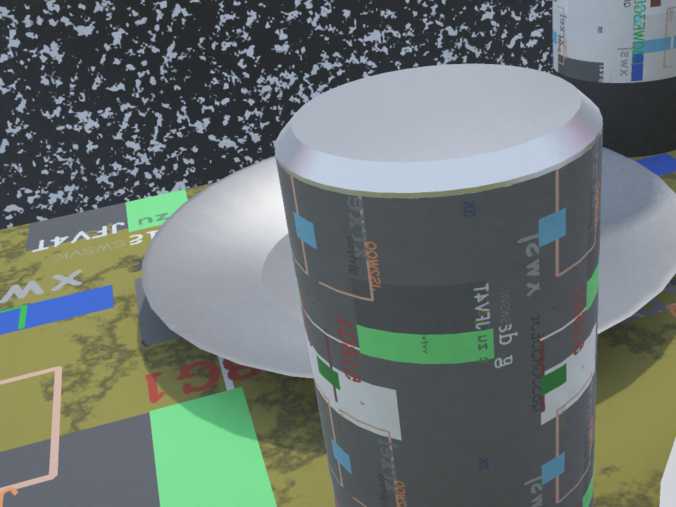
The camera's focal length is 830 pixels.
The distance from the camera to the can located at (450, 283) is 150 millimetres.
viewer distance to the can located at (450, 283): 150 millimetres
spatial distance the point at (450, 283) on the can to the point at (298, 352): 145 millimetres
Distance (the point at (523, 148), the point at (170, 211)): 324 millimetres
